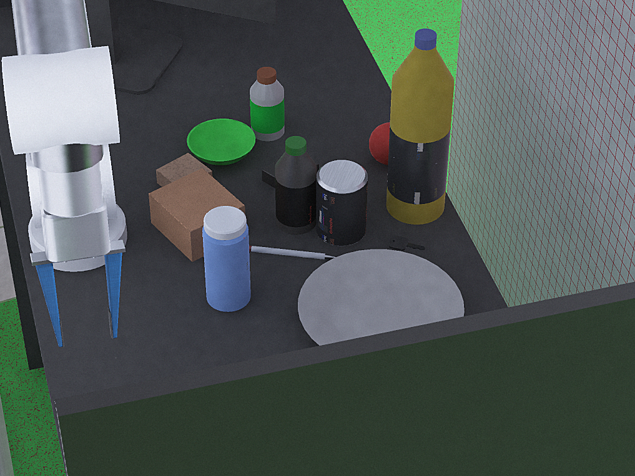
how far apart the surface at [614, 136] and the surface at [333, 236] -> around 0.51 meters
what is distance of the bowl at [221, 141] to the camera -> around 2.4 meters
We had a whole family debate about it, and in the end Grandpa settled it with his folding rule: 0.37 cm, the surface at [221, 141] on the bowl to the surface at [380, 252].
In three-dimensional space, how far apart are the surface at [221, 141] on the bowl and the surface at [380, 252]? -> About 0.37 meters, going by the photo. Is 0.37 cm a typo?
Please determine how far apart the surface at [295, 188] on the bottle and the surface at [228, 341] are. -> around 0.25 meters
